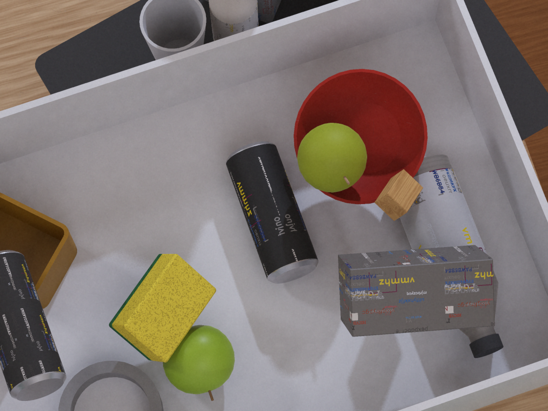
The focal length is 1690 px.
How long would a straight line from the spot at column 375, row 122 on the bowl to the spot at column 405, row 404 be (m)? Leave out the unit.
0.28
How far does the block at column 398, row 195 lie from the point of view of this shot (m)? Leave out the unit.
1.58
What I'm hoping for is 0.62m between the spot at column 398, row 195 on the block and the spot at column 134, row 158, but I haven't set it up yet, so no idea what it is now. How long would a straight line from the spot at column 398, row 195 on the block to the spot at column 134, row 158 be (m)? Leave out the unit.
0.29
